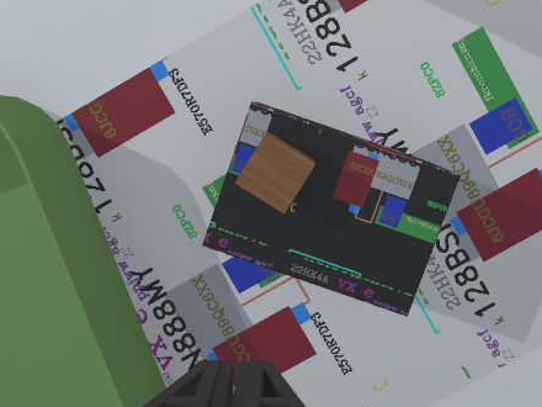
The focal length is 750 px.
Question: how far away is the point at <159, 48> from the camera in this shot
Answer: 425 millimeters.

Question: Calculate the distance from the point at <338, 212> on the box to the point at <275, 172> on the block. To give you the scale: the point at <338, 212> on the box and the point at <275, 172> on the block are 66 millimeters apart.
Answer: 66 millimeters.

